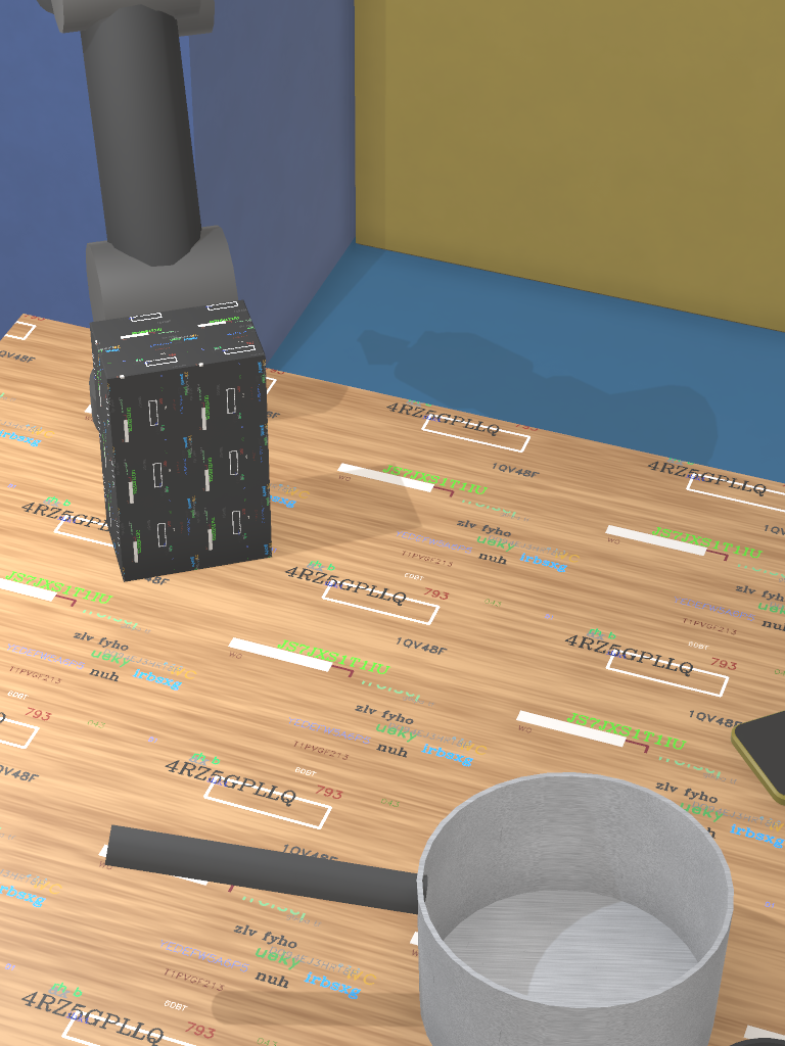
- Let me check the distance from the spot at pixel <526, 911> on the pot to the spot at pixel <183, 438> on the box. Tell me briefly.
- 0.39 meters or so.
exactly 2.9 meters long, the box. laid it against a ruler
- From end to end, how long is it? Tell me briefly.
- It looks closer to 0.18 meters, so I'd double-check that 2.9 meters.
